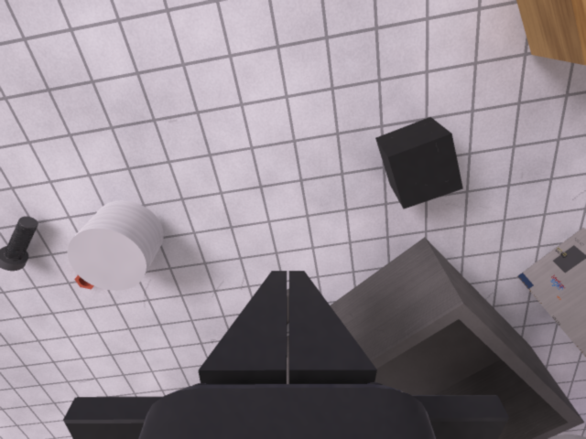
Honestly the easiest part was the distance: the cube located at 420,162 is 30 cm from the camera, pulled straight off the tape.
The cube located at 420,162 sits 30 cm from the camera.
